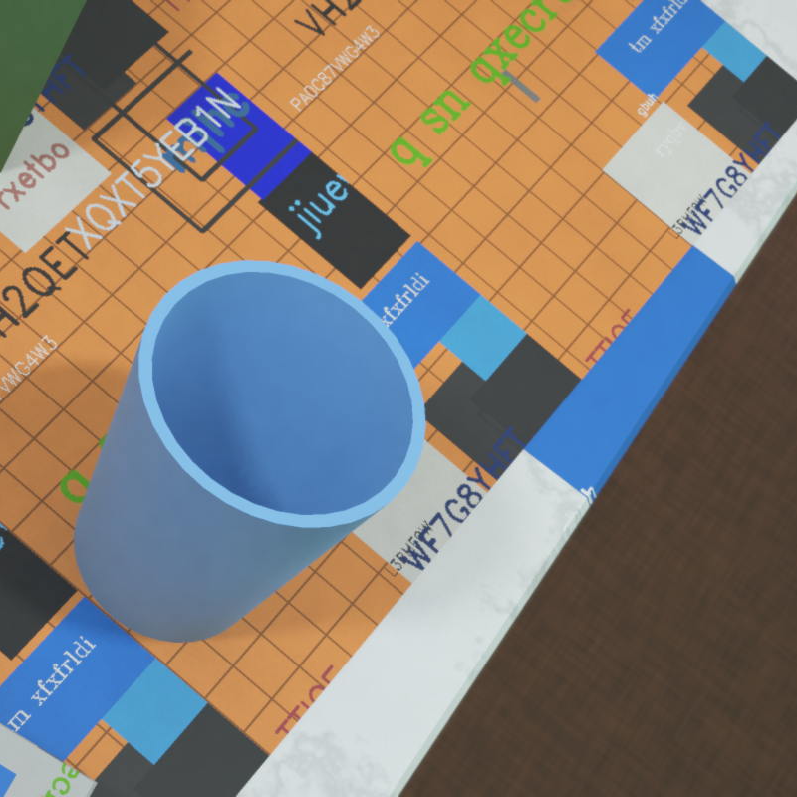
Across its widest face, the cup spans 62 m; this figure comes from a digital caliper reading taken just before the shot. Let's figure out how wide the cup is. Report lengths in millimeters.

It looks closer to 62 mm, so I'd double-check that 62 m.

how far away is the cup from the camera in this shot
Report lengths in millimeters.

The cup sits about 660 mm away.

